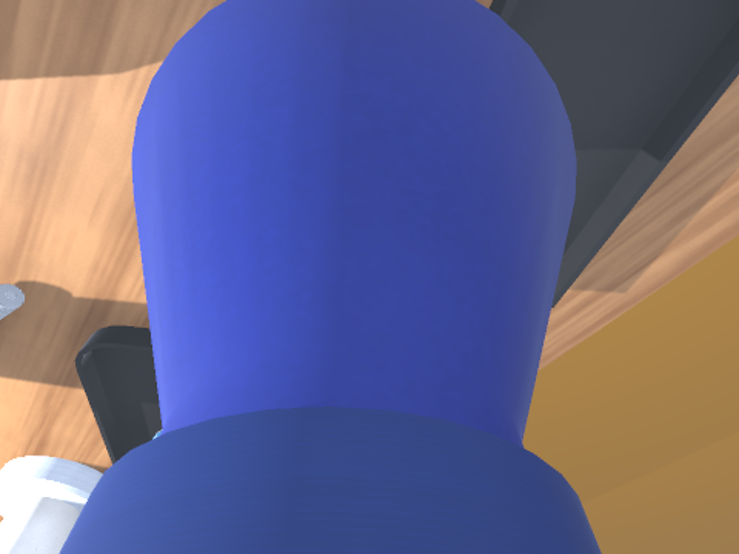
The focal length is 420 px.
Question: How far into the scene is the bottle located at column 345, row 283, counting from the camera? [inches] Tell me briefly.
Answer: It's roughly 1 inch from the lens.

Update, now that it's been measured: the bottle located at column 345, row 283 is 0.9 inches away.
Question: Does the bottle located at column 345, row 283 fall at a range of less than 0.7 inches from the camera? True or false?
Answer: False

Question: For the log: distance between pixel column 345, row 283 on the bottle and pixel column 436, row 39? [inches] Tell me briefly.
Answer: Straight line: 1 inch.

